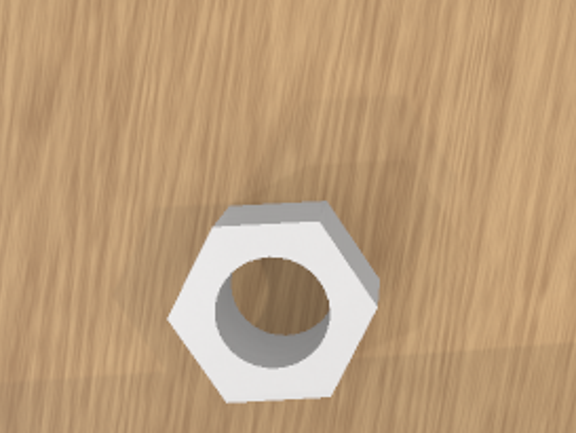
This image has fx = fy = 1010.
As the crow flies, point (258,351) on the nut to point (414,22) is 8.1 cm.
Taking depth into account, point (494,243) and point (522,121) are 2.9 cm apart.
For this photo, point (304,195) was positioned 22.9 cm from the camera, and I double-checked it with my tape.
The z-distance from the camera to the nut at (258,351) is 22.5 cm.
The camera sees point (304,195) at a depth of 22.9 cm.
